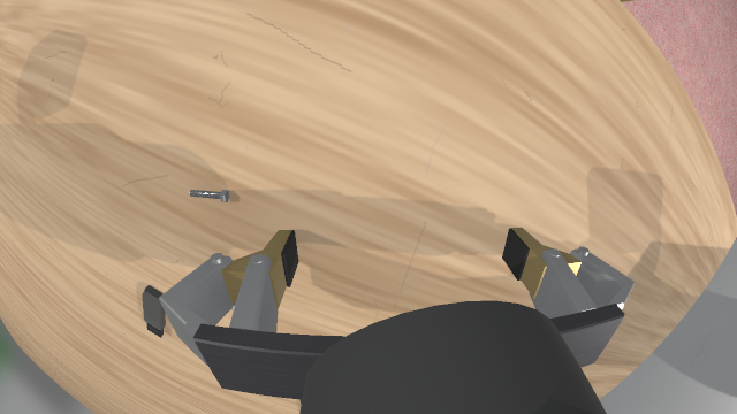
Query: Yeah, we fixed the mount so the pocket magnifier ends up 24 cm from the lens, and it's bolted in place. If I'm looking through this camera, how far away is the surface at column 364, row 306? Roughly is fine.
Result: 13 cm
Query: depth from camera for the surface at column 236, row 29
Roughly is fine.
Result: 8 cm
